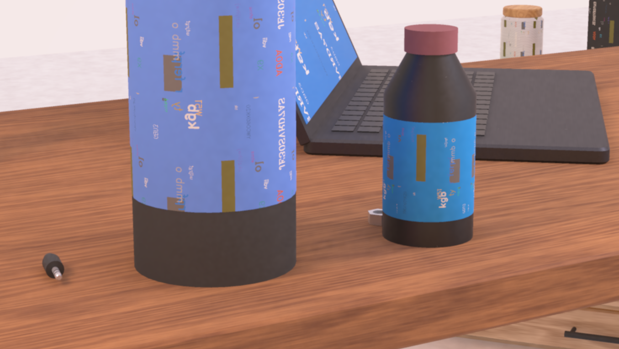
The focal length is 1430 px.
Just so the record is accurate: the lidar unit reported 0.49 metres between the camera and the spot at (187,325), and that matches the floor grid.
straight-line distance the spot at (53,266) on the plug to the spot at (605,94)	0.459 metres
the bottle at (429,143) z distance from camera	0.567 metres
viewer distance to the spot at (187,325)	0.49 metres
